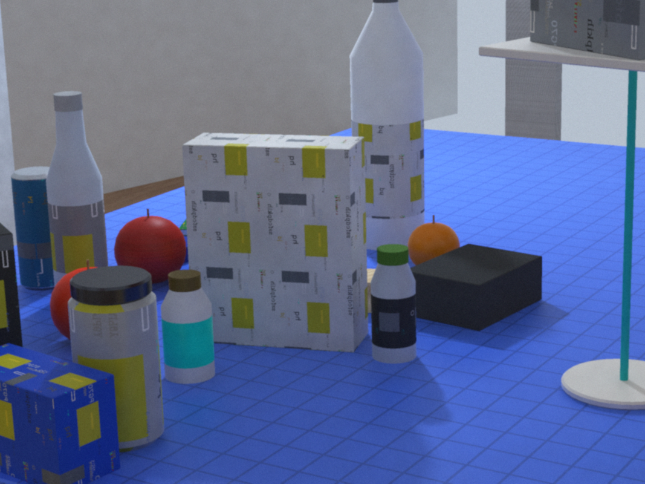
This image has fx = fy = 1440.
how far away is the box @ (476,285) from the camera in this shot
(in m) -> 1.441 m
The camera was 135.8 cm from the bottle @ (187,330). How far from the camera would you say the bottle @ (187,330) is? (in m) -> 1.358 m
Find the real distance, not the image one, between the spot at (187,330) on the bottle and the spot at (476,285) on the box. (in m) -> 0.315 m
